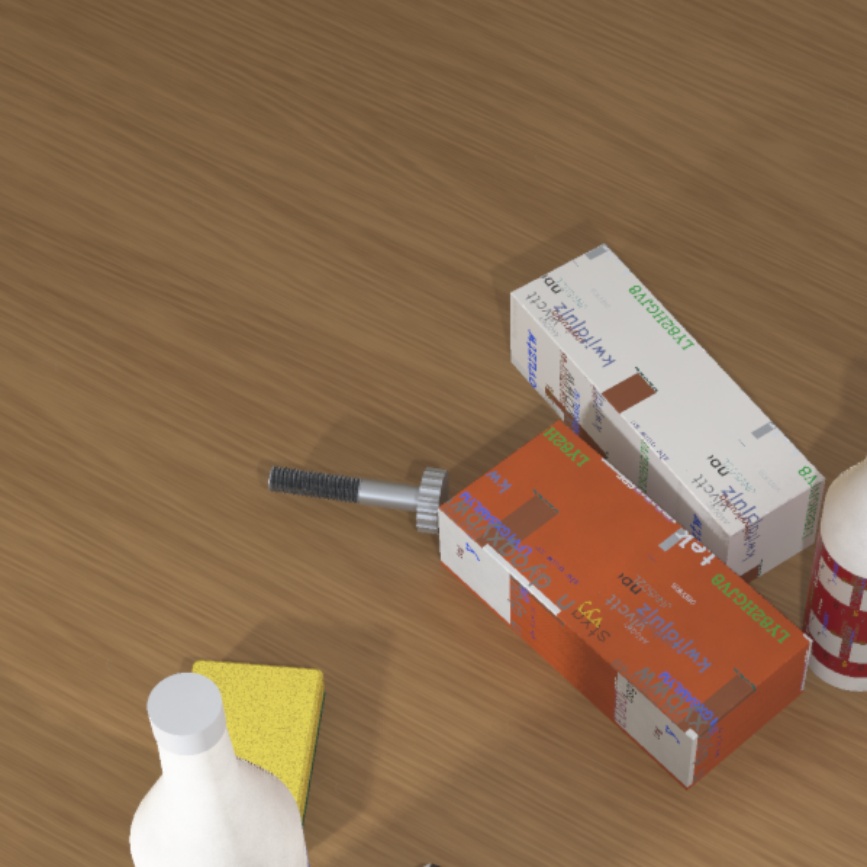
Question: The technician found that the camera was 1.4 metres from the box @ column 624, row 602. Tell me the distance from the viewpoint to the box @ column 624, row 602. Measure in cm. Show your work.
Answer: Depth: about 140.0 cm (as stated)
So the depth is 140.0 cm.
